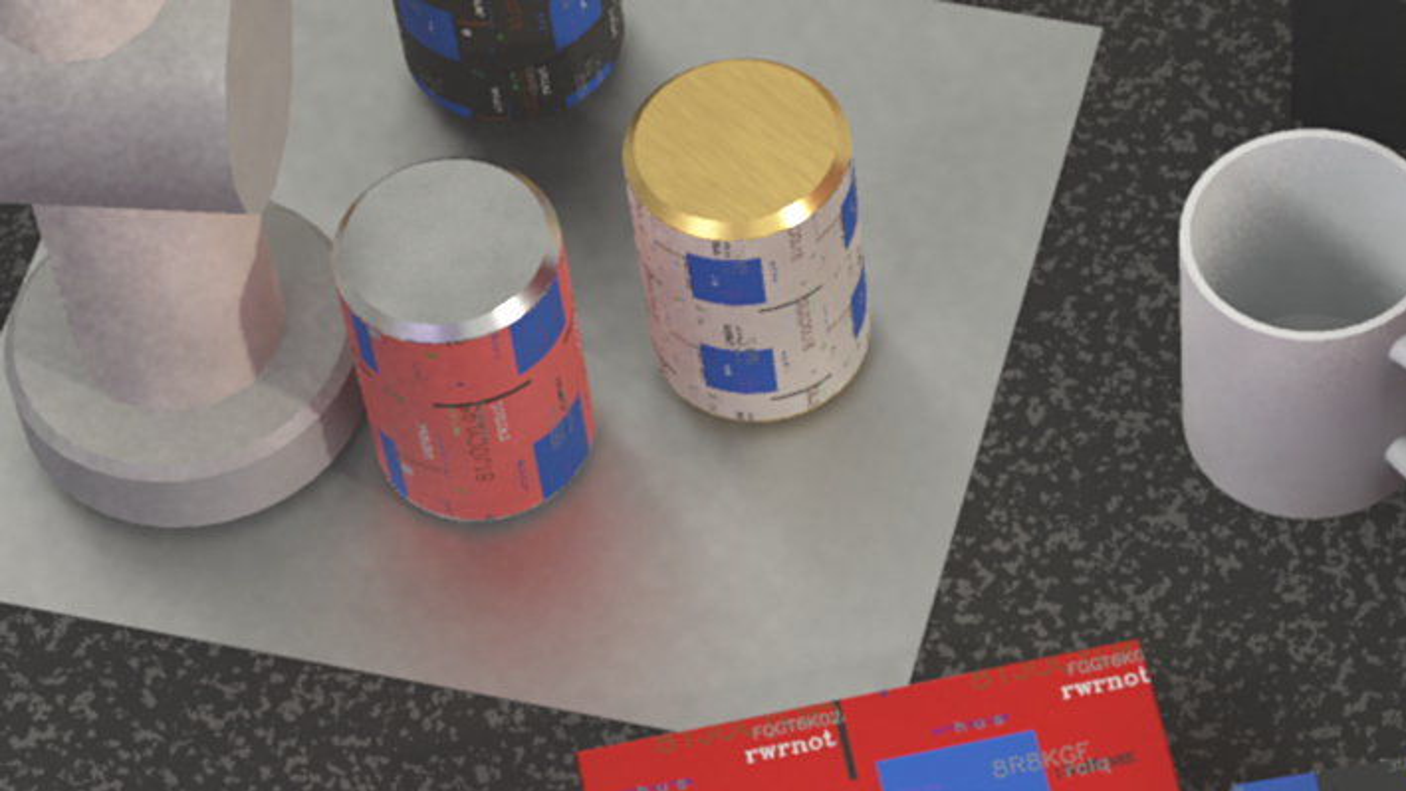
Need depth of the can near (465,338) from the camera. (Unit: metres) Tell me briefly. I'd estimate 1.63m.
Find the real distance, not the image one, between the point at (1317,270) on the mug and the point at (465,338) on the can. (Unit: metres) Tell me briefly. About 0.29m apart.
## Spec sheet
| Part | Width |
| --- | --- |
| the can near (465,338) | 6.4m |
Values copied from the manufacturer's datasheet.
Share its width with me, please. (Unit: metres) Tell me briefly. I think there's been a mix-up: it looks like 0.07m, not 6.4m.
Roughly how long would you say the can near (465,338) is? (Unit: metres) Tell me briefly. around 0.13m
